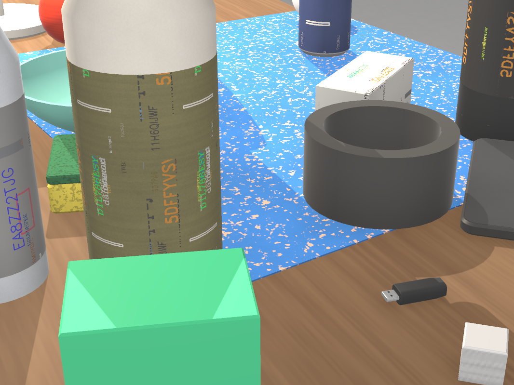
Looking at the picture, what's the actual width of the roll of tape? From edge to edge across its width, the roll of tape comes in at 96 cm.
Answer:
That 96 cm doesn't fit this picture. I'd estimate 96 millimeters.
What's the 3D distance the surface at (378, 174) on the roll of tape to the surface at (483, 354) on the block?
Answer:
150 millimeters
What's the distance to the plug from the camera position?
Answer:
423 millimeters
